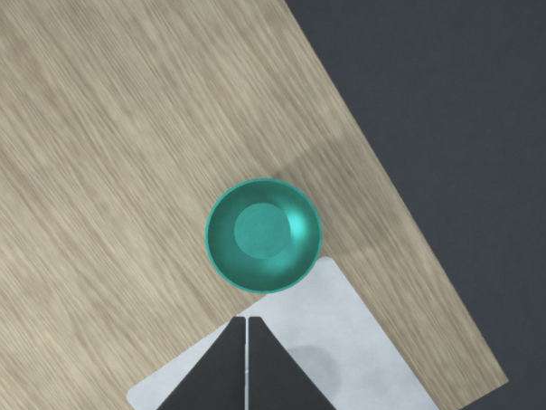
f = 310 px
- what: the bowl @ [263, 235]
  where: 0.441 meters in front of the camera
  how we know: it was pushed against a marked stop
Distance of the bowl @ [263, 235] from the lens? 0.441 meters
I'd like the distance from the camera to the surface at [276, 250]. 0.444 meters
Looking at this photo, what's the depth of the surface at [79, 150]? 0.417 meters
